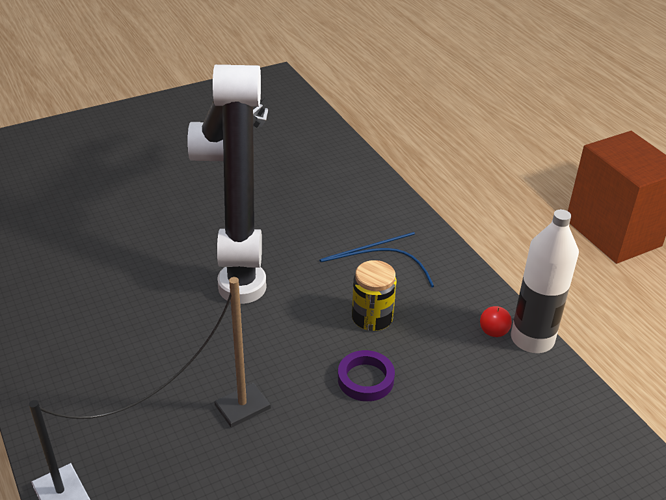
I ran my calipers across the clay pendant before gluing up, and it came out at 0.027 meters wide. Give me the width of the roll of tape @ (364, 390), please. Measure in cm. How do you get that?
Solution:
Distance from the camera ≈ 163.6 cm
Endpoints: (337, 375), (394, 375)
Size in the image = 394 - 337 = 57 px
Focal length ≈ 880 px
Physical size = distance from the camera * size in the image / focal length = 163.6 * 57 / 880 = 10.6 cm
